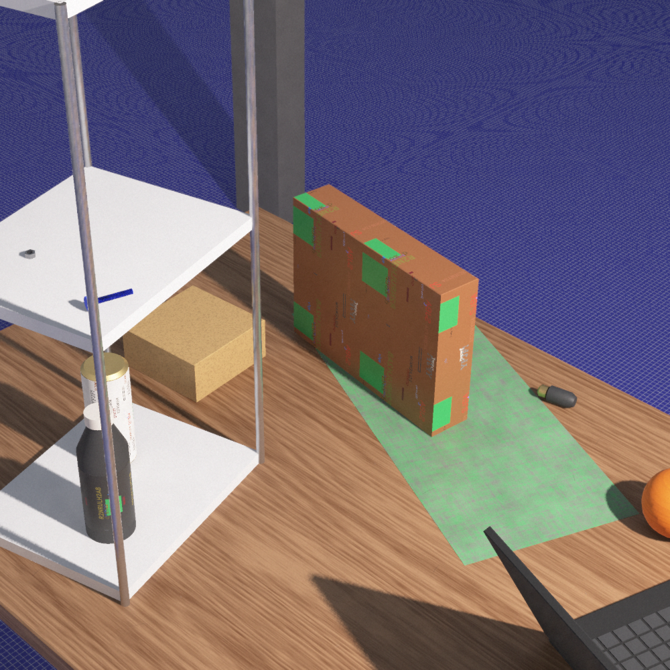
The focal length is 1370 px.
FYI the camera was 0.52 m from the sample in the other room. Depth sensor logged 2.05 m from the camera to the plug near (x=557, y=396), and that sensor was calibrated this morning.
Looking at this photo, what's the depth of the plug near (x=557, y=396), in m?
2.05 m
